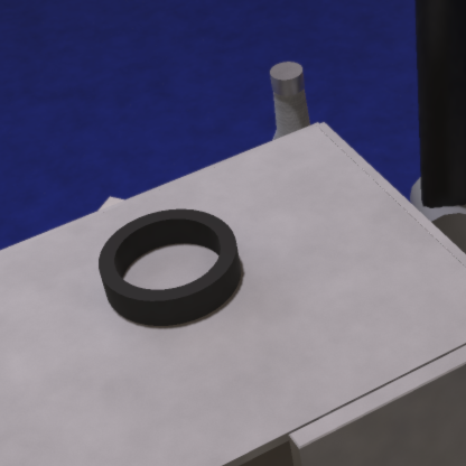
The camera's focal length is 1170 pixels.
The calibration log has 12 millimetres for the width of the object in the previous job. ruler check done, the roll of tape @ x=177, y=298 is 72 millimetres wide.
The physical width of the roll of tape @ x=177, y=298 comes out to 72 millimetres.
